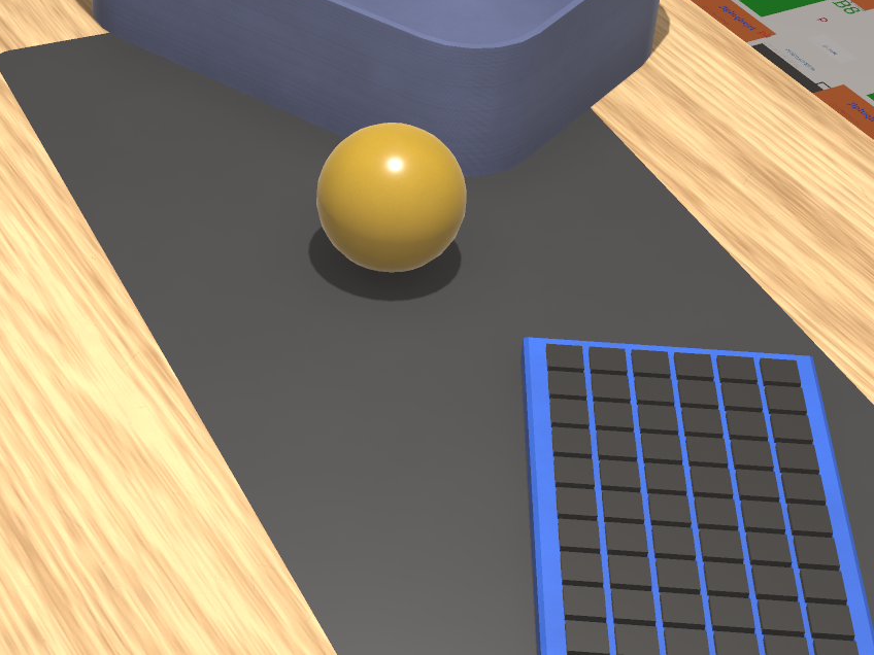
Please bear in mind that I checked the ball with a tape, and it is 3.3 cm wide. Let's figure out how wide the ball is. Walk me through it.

True size = 3.3 cm, as given
Answer: 3.3 cm
